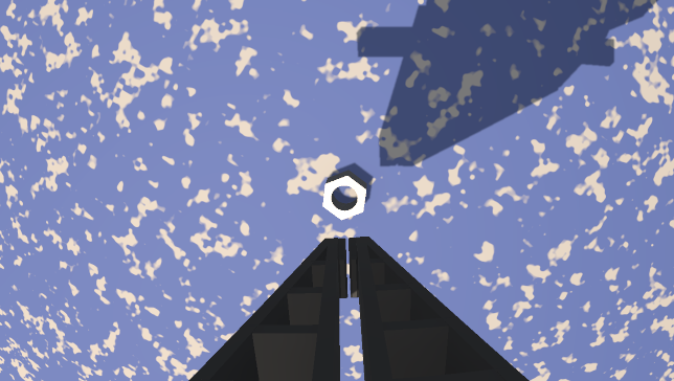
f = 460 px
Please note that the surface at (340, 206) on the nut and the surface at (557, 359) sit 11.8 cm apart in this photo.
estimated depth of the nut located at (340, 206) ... 15.6 cm
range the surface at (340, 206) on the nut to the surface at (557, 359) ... 11.8 cm
